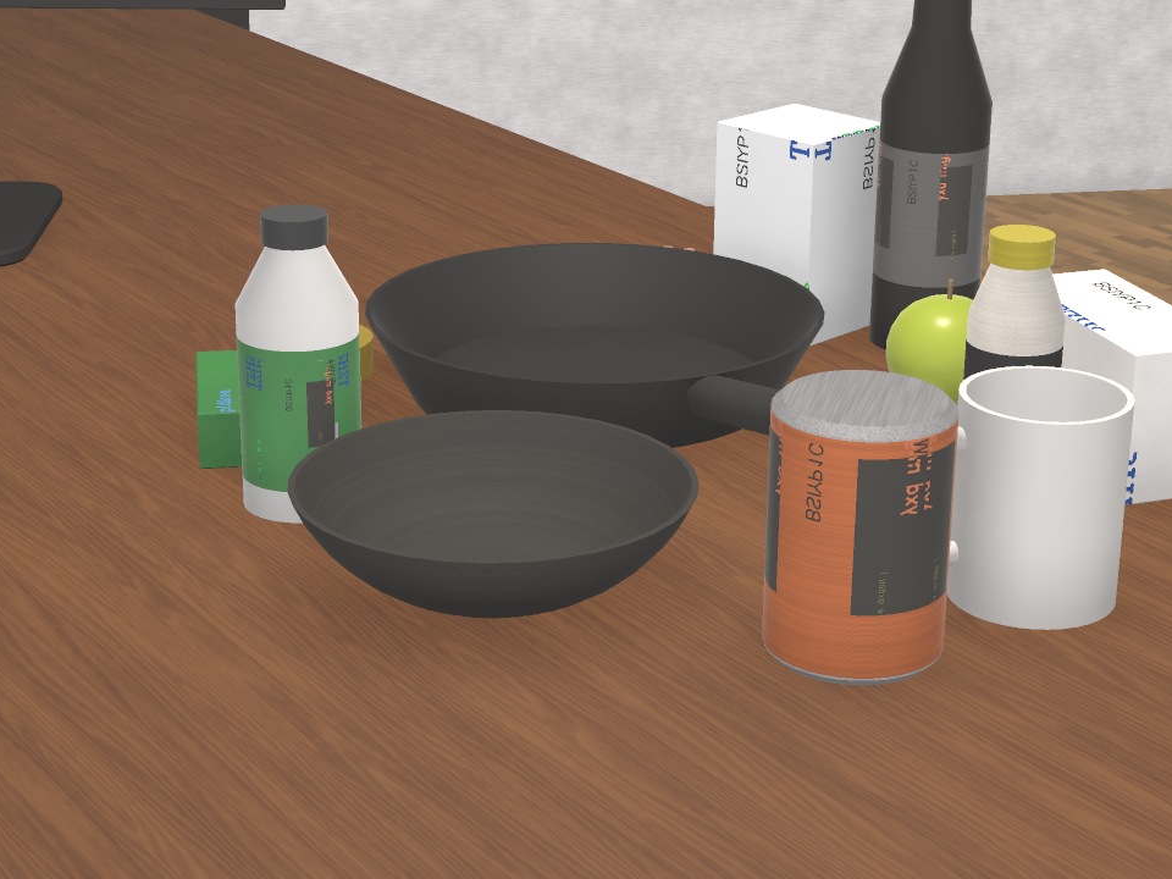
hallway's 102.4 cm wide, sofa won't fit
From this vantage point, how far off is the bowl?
111.6 cm.
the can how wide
7.2 cm.
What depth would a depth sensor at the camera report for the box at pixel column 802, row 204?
134.2 cm.
